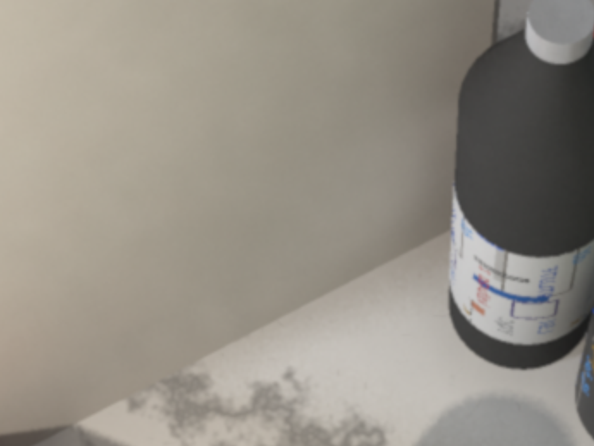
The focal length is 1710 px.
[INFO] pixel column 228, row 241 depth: 36 in
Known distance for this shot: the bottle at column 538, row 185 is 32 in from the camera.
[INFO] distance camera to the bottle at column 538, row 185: 32 in
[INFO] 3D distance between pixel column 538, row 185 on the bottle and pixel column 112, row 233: 8 in
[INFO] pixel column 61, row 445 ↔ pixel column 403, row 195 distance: 10 in
